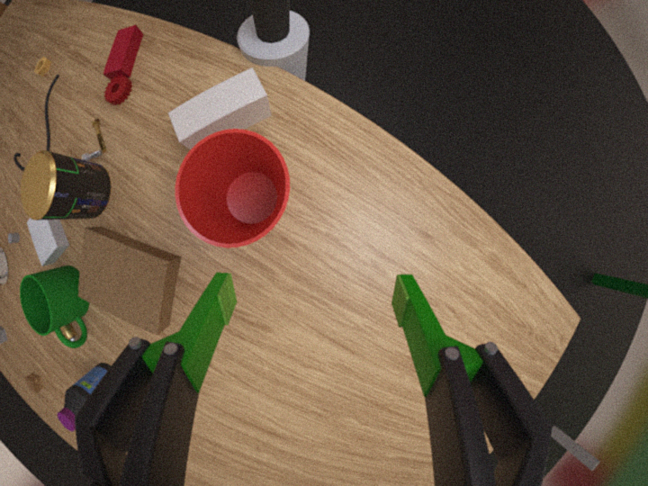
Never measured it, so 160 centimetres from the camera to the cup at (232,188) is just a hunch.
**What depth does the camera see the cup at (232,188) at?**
28.4 centimetres

